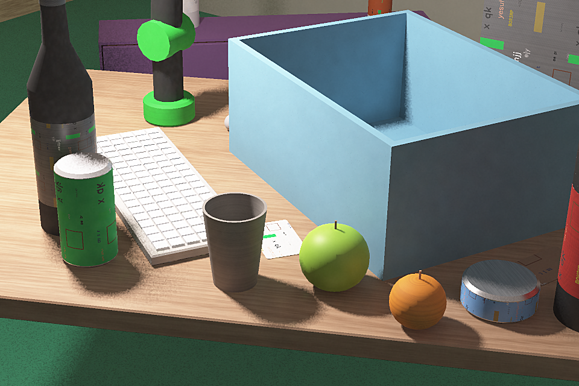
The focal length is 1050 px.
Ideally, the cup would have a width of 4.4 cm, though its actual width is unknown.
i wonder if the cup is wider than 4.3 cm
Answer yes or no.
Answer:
yes
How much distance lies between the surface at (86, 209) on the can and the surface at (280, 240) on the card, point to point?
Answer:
24.4 cm
